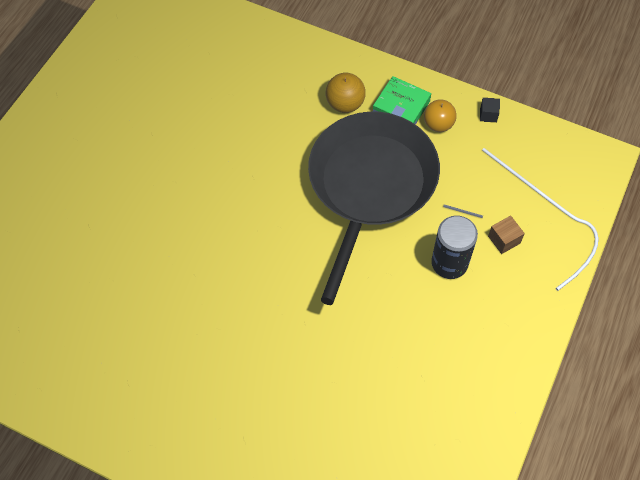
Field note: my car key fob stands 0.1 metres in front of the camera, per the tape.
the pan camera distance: 1.6 metres
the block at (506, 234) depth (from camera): 1.5 metres
